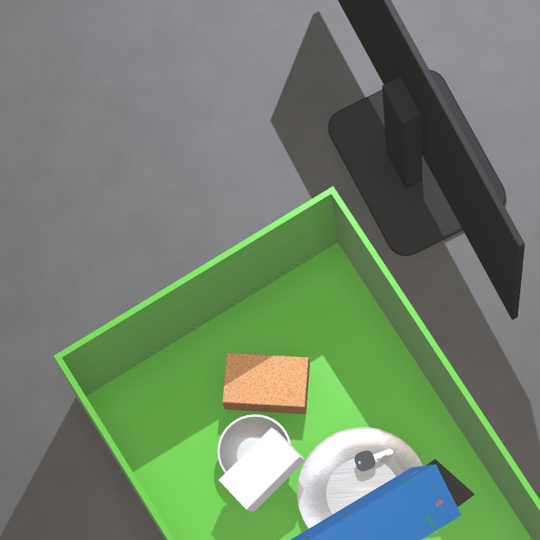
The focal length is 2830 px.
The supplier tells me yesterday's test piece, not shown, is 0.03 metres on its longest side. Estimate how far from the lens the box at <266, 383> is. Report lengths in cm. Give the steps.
Real size ≈ 10.6 cm
Edges: (224, 380), (307, 385)
Apparent size = √((307 - 224)² + (385 - 380)²) = 83 px
Distance = focal length · real size / apparent size = 2830 · 10.6 / 83 = 361.4 cm
